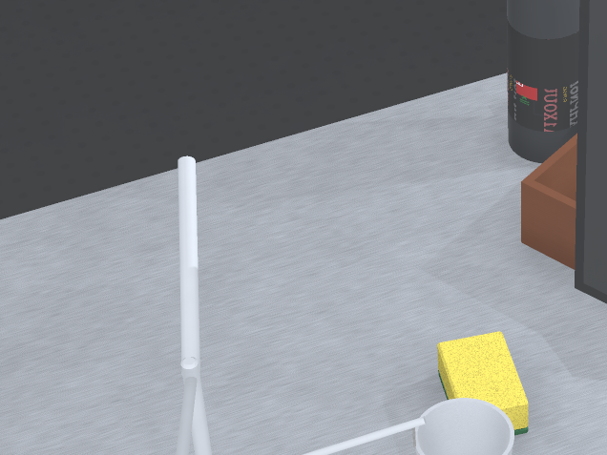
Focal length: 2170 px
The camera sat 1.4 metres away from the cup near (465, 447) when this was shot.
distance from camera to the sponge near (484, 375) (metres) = 1.6
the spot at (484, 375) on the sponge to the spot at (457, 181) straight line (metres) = 0.3
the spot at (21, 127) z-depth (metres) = 3.1
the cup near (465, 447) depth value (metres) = 1.4
